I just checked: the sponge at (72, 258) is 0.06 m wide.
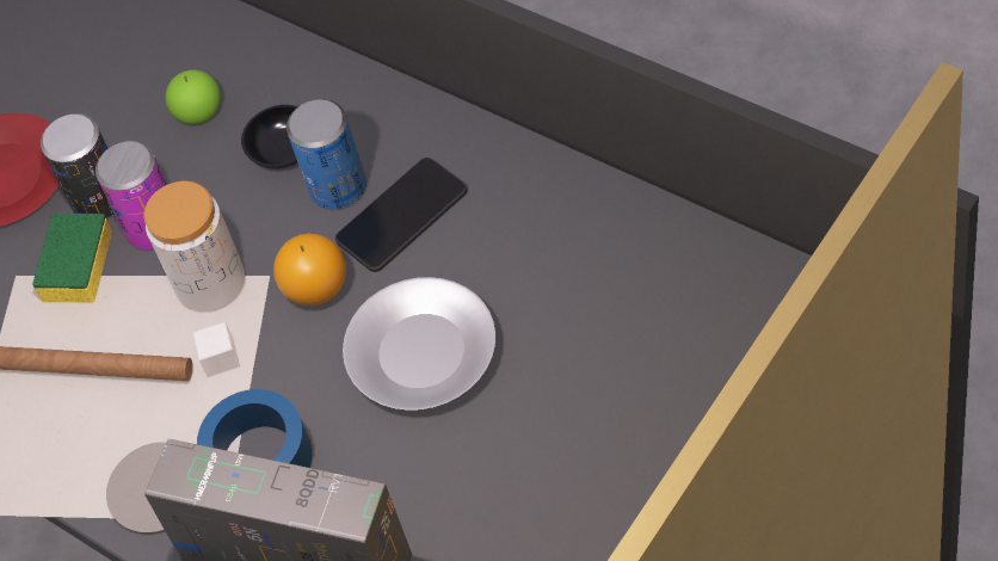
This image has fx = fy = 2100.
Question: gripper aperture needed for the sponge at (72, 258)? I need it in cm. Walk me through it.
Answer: Actual size = 6.0 cm, as given
No estimate is needed, so the answer is 6.0 cm.
